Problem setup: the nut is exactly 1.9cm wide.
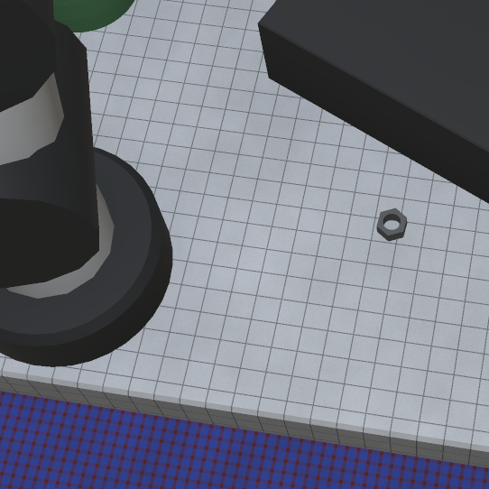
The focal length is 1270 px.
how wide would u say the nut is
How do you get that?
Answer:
Actual span ≈ 1.9 cm (your figure)
So the width is 1.9 cm.
